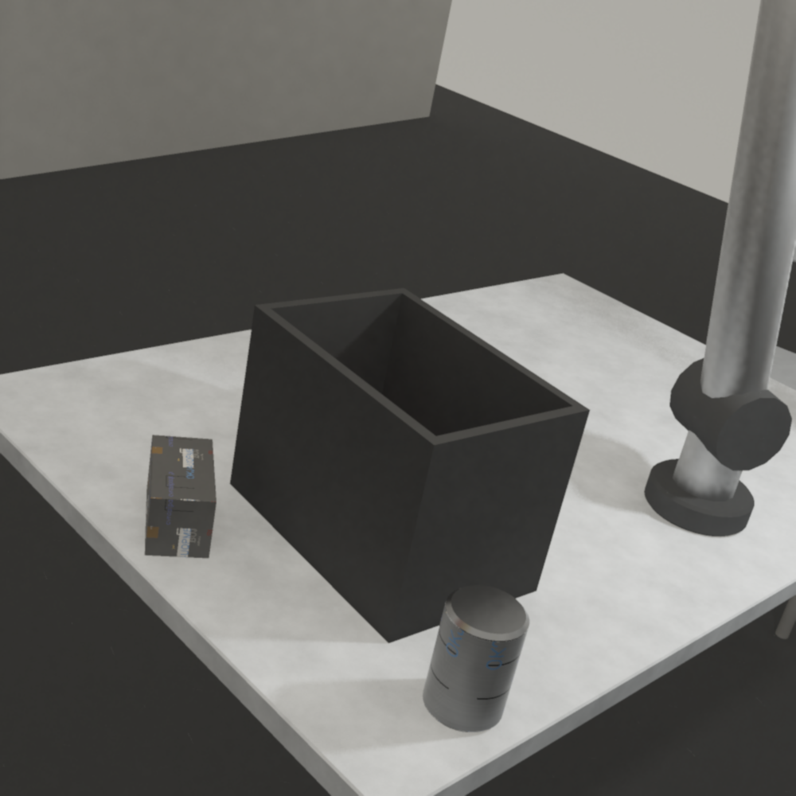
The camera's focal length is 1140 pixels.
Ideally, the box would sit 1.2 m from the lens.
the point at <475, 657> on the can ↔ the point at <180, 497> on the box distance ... 0.341 m
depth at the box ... 1.117 m
